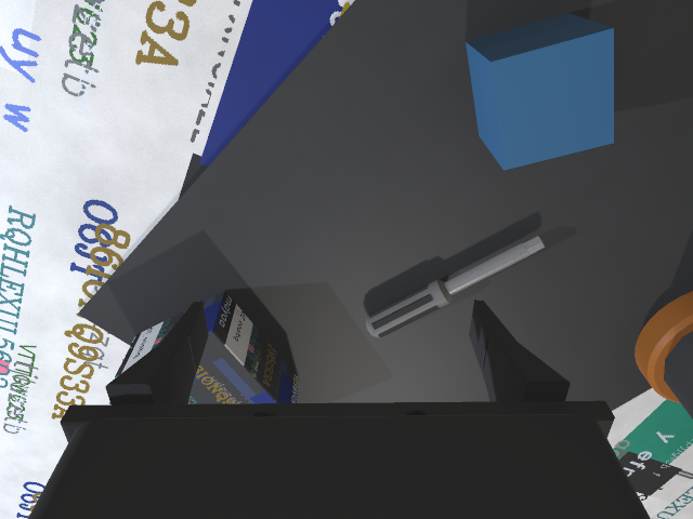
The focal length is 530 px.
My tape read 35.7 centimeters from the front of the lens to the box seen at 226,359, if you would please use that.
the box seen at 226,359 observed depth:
35.7 centimeters
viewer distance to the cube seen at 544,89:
25.6 centimeters
